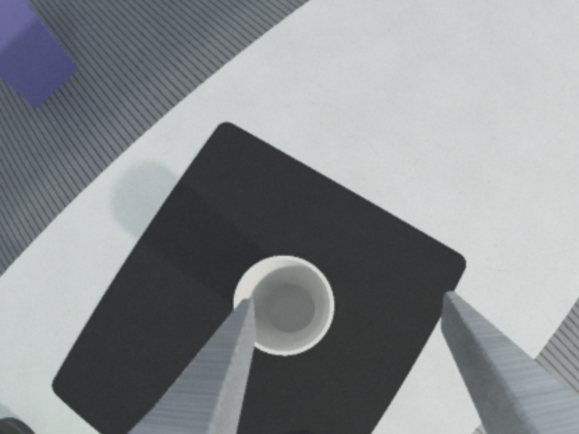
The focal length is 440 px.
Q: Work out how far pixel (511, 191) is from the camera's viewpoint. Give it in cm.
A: 46 cm.
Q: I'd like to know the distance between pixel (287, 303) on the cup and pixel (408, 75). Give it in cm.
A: 31 cm.
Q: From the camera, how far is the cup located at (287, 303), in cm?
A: 44 cm.
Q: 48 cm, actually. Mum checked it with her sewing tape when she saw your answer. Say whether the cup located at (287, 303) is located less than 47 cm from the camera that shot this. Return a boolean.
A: False
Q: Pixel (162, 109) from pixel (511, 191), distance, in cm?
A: 139 cm.
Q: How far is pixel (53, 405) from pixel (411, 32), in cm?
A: 70 cm.
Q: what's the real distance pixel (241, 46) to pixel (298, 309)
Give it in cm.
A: 141 cm.
